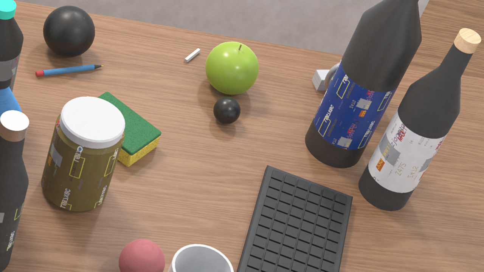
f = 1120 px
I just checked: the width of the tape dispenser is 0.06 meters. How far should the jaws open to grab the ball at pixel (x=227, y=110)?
0.04 meters
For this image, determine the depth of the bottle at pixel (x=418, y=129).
1.5 meters
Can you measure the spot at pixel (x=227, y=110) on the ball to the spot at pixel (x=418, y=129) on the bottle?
0.28 meters
